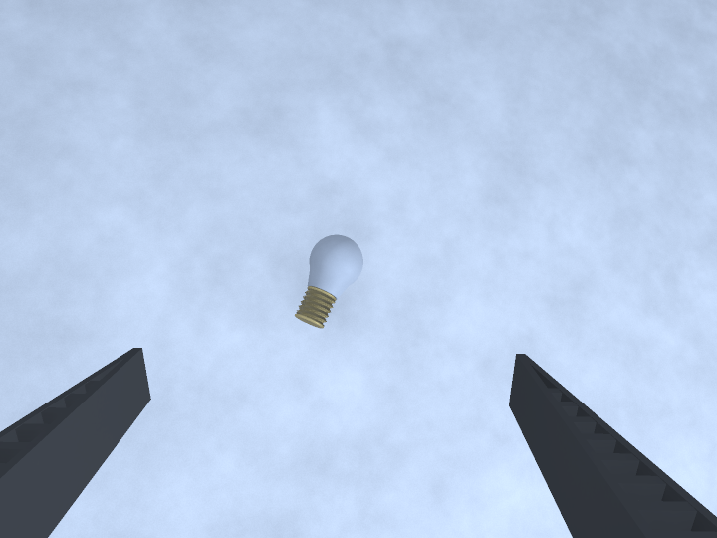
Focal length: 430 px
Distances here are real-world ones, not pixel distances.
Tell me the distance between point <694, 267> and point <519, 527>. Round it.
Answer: 31cm
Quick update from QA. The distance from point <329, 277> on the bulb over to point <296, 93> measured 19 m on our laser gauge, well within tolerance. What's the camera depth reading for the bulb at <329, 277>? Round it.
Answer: 33cm
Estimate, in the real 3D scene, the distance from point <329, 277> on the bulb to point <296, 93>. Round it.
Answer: I think there's been a mix-up: it looks like 19cm, not 19 m.
